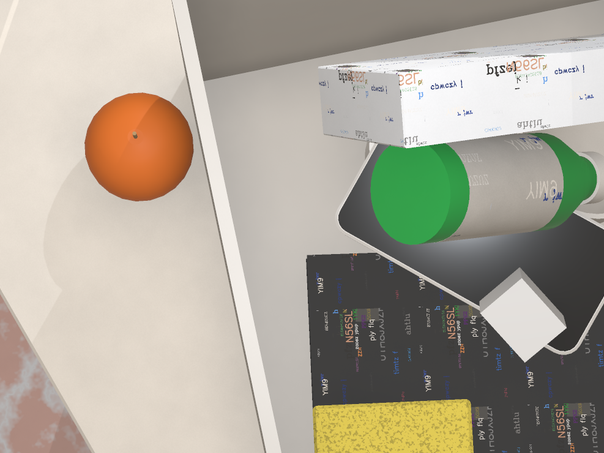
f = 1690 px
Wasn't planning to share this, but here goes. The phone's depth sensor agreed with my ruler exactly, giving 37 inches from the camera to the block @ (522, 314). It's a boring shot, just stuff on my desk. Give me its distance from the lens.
37 inches
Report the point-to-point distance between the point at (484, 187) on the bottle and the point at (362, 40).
11 inches
